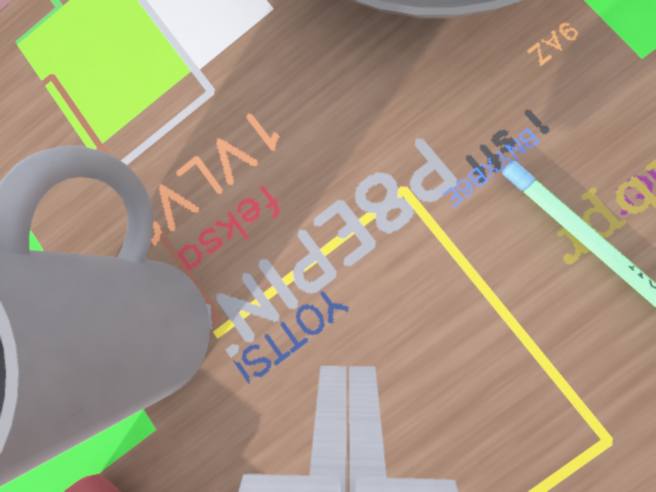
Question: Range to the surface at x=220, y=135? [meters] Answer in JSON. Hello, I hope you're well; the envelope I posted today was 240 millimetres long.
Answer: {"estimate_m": 0.195}

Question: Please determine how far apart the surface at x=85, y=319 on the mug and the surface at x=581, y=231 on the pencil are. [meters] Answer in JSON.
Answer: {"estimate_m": 0.18}

